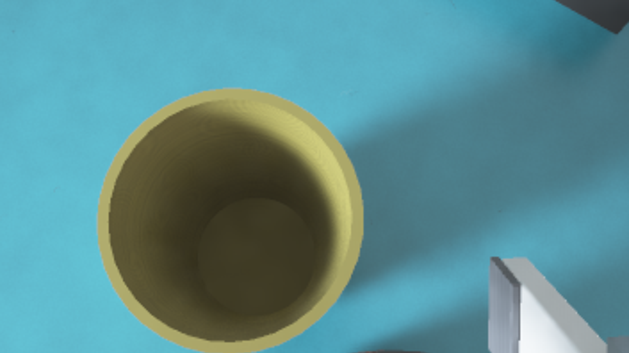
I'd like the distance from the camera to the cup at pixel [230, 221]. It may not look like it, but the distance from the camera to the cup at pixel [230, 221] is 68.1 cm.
68.1 cm

